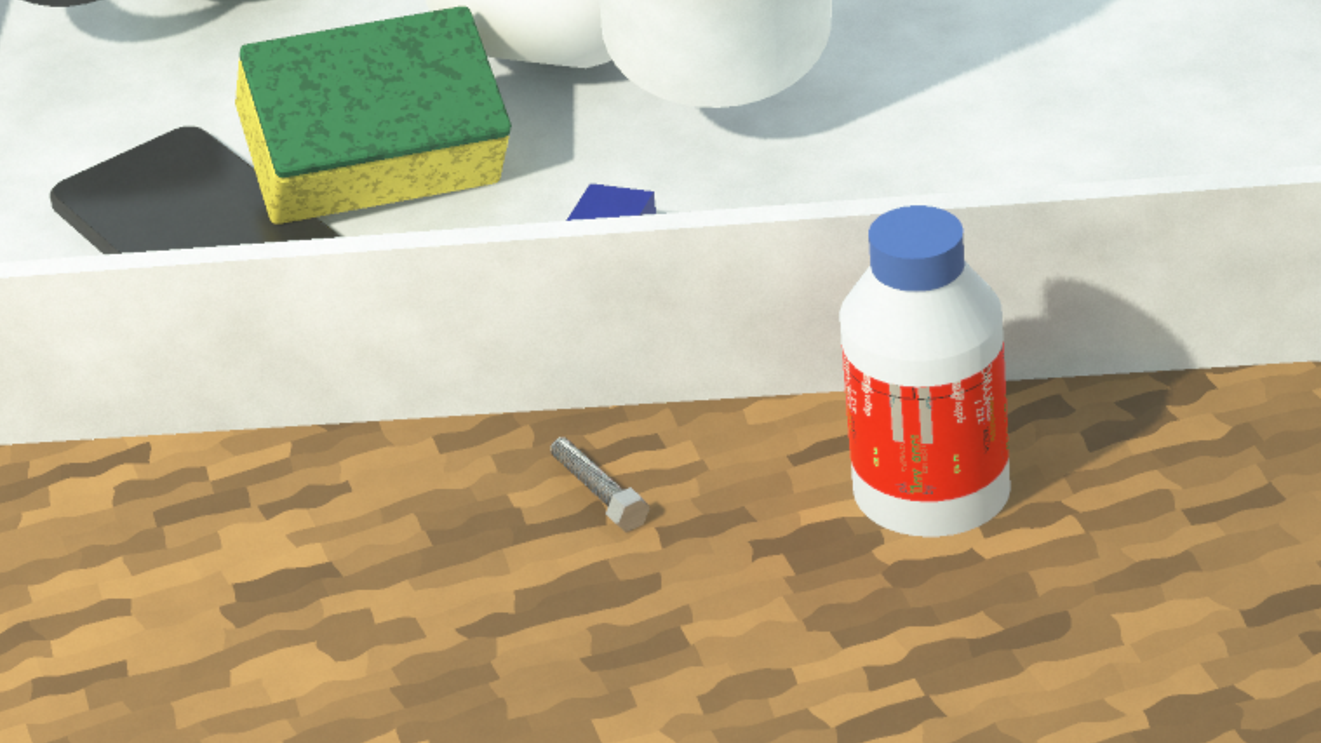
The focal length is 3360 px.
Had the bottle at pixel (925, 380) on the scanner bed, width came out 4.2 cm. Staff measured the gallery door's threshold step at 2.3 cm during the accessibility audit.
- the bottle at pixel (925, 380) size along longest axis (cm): 9.4
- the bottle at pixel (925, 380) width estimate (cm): 4.2
